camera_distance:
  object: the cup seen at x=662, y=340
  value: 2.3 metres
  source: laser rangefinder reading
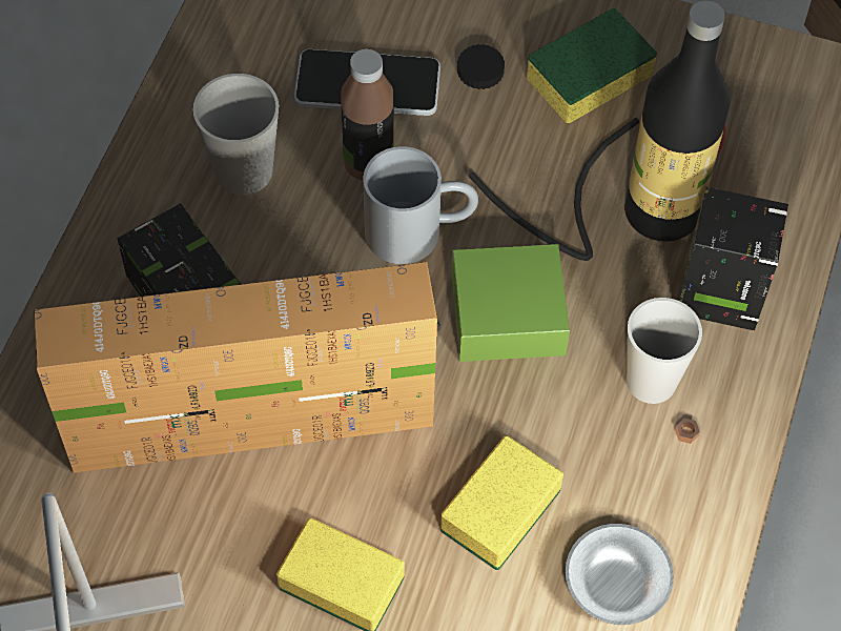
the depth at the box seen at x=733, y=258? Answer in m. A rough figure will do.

2.2

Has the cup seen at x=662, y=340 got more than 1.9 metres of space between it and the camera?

Yep

